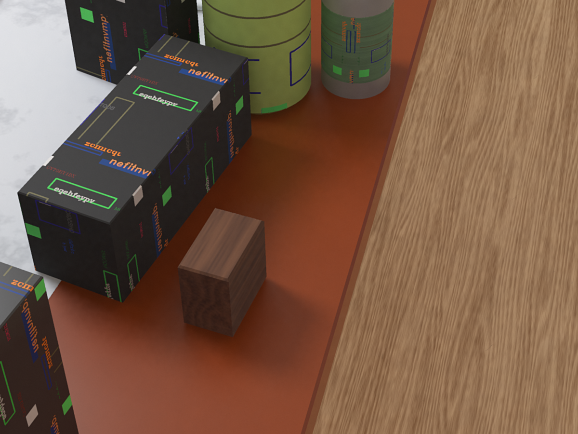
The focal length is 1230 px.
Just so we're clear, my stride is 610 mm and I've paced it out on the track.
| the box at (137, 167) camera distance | 773 mm |
